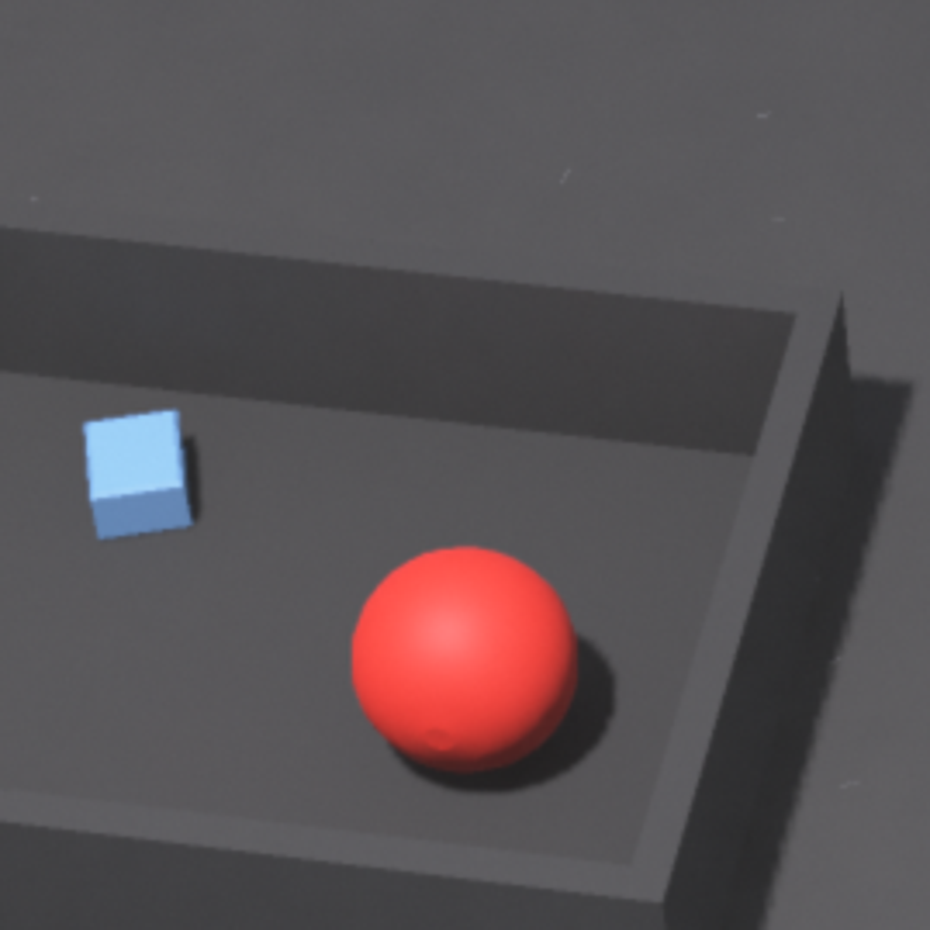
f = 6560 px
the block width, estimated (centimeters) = 3
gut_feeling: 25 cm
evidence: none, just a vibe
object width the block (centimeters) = 3
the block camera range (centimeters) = 217
